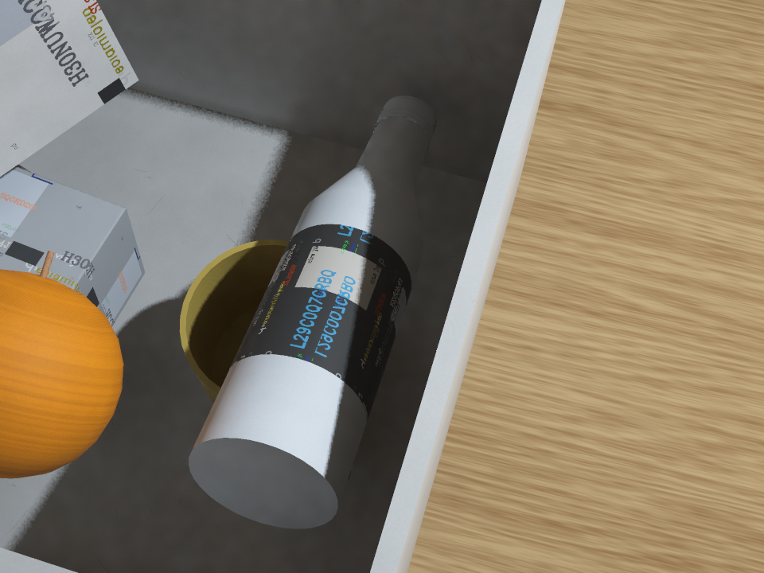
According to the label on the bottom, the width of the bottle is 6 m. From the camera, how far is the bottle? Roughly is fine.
40 centimeters
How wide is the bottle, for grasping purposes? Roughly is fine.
Roughly 6 centimeters. The 6 m figure must have the wrong number or unit.
